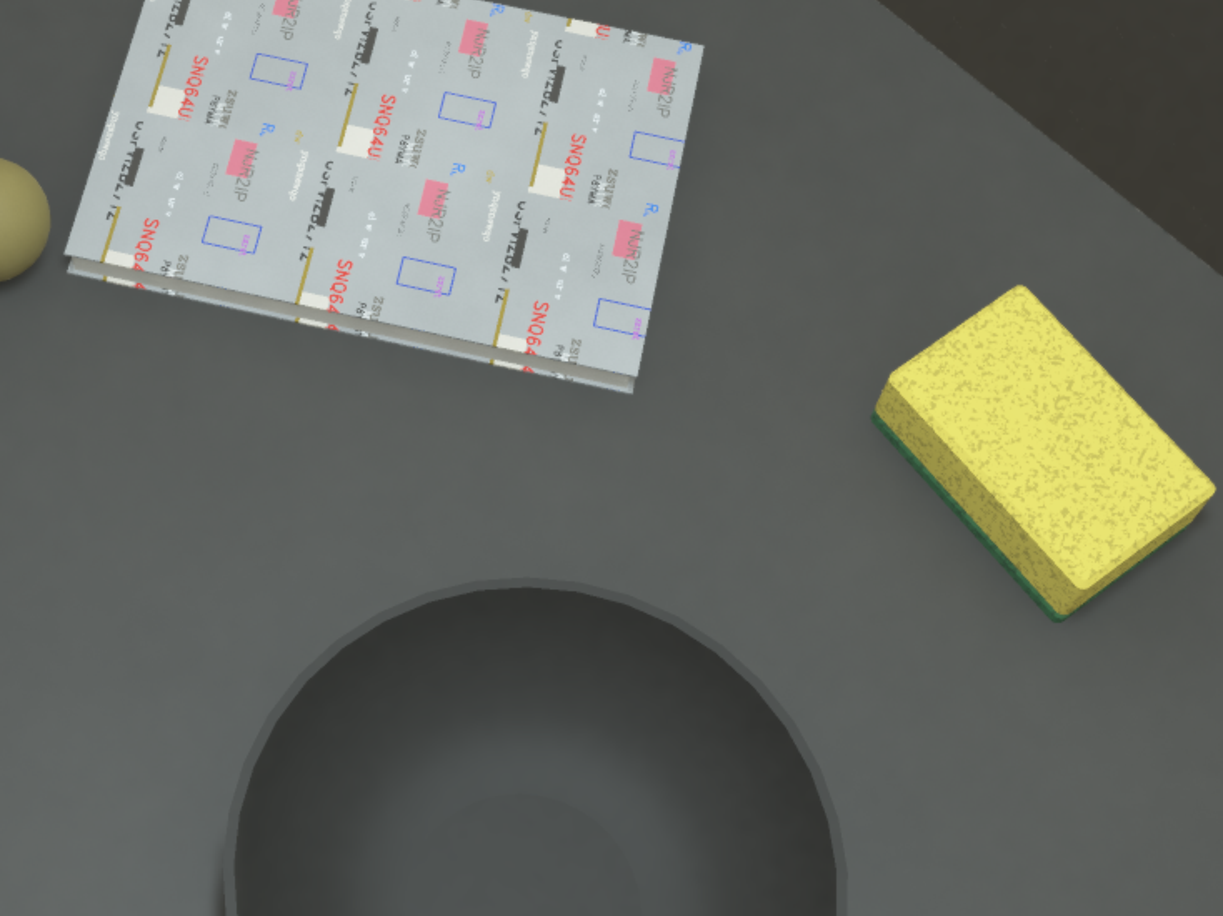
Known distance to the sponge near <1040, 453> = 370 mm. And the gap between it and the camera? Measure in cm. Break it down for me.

Distance from the camera ≈ 37.0 cm (from the question)
There's nothing to calculate: the depth is 37.0 cm.
